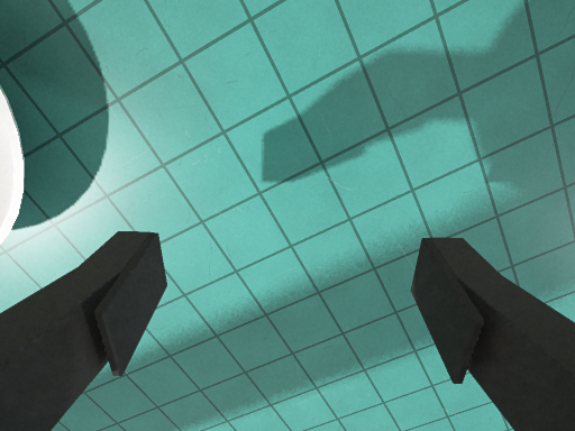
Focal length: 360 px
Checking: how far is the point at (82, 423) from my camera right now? Roughly 20 centimeters from the viewpoint.
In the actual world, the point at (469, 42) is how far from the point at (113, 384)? About 22.4 centimeters, straight-line.
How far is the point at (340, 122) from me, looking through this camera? About 13.3 centimeters.
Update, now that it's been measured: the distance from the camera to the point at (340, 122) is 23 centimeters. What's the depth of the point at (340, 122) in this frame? Based on your figure, 23 centimeters.
